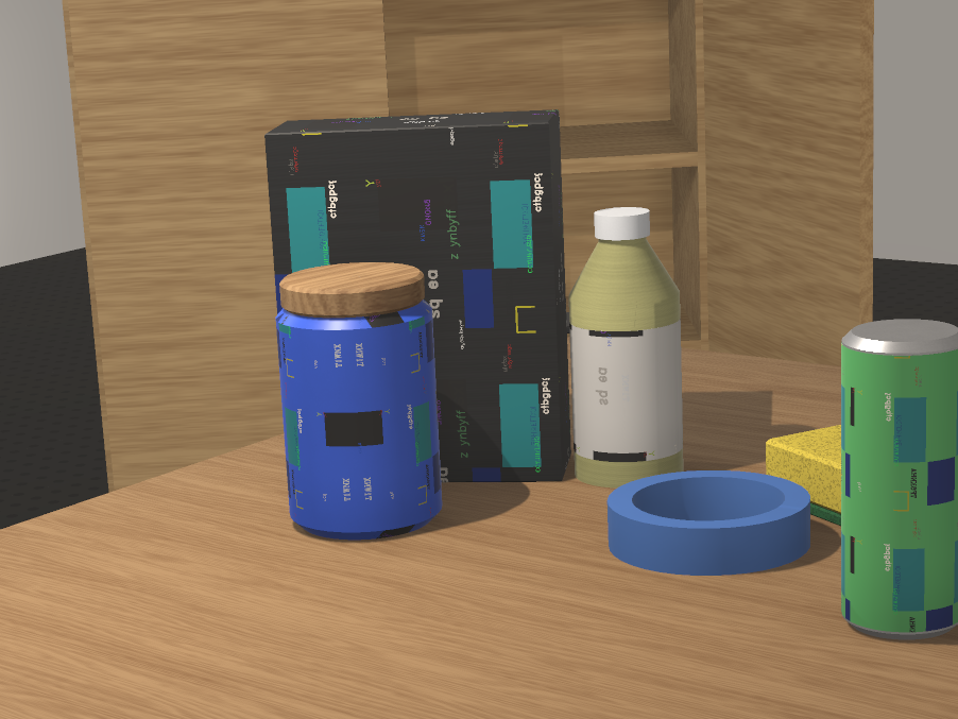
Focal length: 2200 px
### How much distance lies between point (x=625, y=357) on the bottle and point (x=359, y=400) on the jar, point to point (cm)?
16.1 cm

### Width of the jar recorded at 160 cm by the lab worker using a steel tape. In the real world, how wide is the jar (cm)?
That 160 cm doesn't fit this picture. I'd estimate 8 cm.

